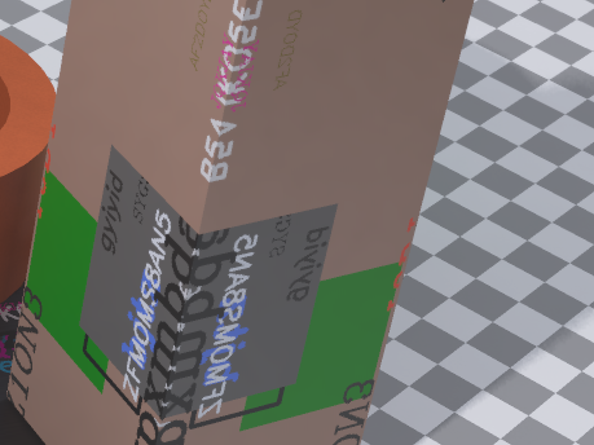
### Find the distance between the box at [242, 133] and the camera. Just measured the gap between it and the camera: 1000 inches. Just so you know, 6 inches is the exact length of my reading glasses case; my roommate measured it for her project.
I think there's been a mix-up: it looks like 24.8 inches, not 1000 inches.

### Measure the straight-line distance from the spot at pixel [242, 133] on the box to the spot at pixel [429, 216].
9.4 inches.

